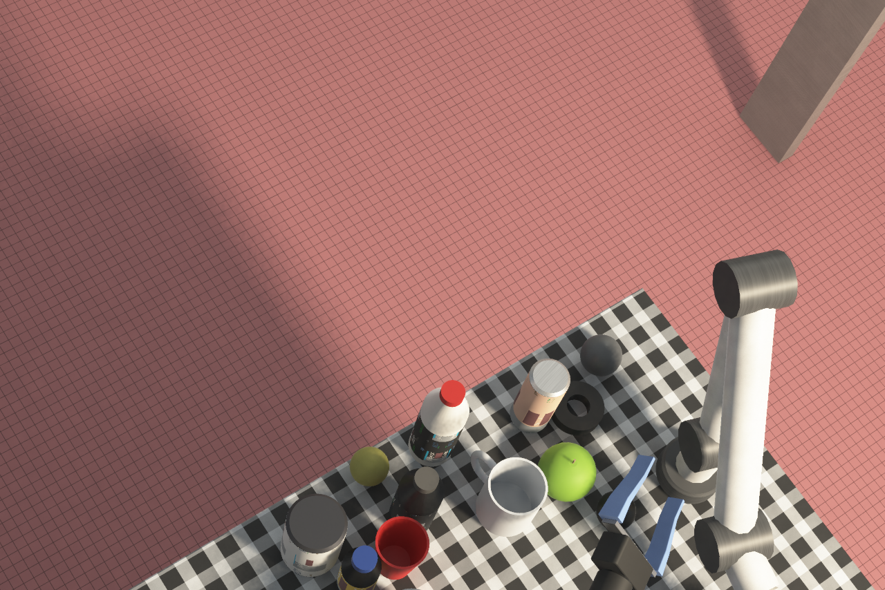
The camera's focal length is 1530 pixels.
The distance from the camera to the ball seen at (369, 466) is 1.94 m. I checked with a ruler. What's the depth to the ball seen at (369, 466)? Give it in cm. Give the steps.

Depth = 194.0 cm (as stated)
Answer: 194.0 cm
